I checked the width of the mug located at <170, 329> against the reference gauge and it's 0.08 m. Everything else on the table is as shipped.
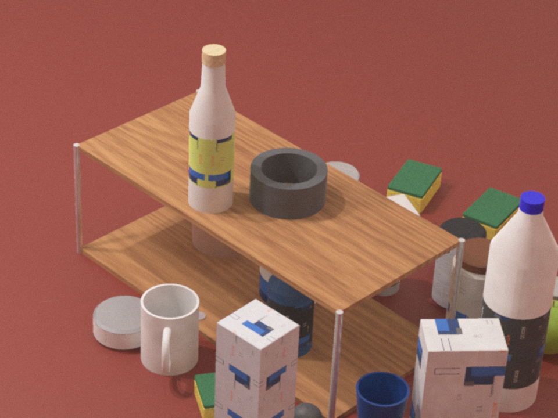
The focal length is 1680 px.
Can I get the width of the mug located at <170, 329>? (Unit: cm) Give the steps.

Physical size = 8.0 cm (your figure)
Answer: 8.0 cm
